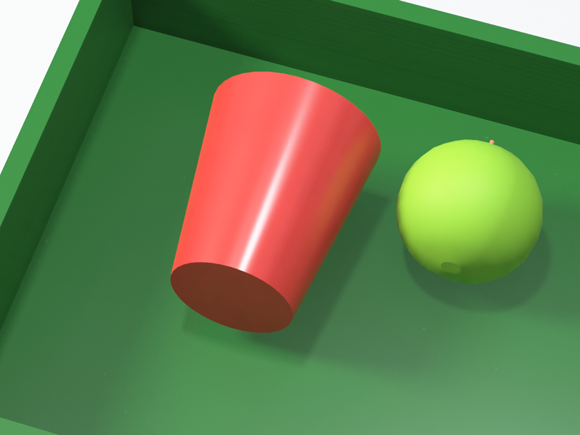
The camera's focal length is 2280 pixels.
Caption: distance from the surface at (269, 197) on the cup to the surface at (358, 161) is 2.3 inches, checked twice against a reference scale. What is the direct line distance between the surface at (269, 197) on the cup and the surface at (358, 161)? 2.3 inches
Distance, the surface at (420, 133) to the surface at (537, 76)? around 3.1 inches
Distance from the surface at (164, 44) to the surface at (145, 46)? around 0.4 inches
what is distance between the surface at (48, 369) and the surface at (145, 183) around 4.7 inches
